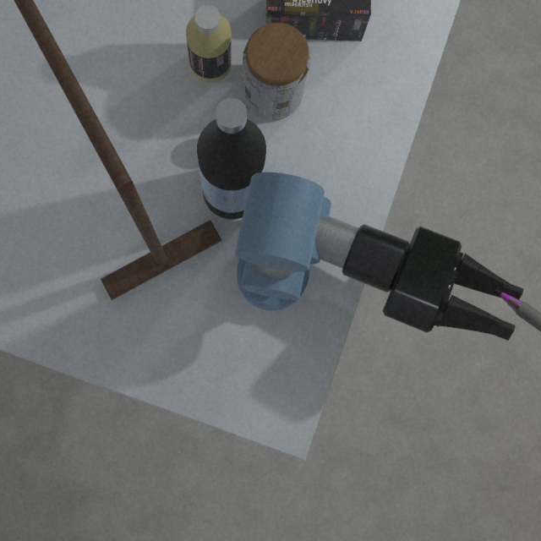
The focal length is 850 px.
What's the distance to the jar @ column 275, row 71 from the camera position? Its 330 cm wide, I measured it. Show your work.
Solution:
330 cm can't be right, so I'll go by the picture.
Actual span: about 7.8 cm
Opposite edges: (243, 70), (308, 72)
Span in the image = sqrt((308 - 243)^2 + (72 - 70)^2) = 65 px
Distance = focal length * actual span / span in the image = 850 * 7.8 / 65 = 102.0 cm
